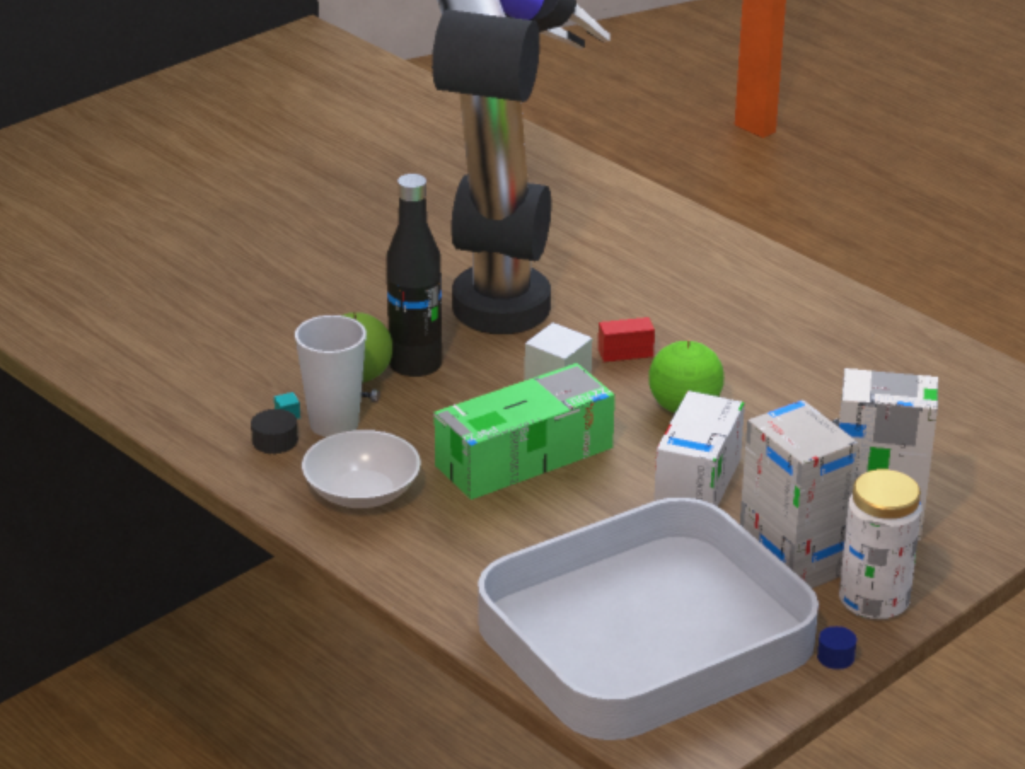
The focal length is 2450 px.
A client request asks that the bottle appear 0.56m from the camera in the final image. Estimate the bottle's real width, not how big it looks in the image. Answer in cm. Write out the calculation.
Depth ≈ 266.5 cm
Opposite edges: (387, 275), (440, 275)
Apparent size = 440 − 387 = 53 px
Real size = depth × apparent size / focal length = 266.5 × 53 / 2450 = 5.8 cm
